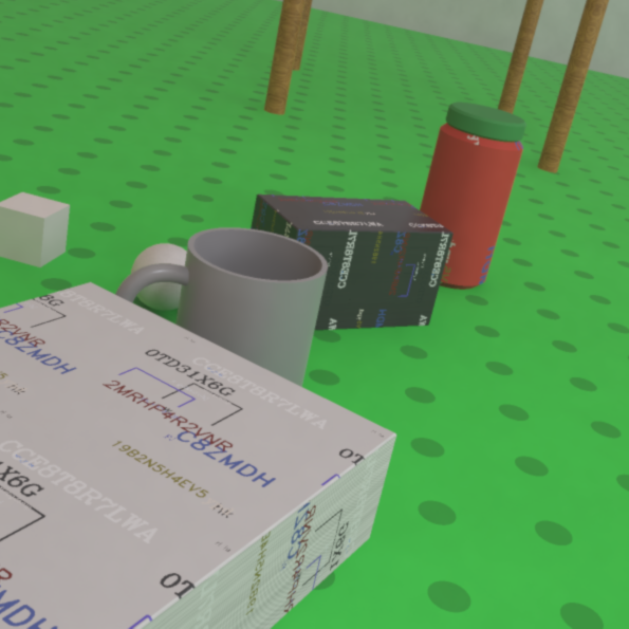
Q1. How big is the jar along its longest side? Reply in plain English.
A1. About 145 mm, I think.

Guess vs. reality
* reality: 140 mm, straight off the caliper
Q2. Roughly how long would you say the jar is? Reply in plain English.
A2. You said it's 140 mm.

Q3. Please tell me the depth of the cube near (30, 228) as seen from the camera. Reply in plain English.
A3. The depth is 579 mm.

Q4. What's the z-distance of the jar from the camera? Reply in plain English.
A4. 677 mm from the camera.

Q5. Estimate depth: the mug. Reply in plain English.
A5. 450 mm.

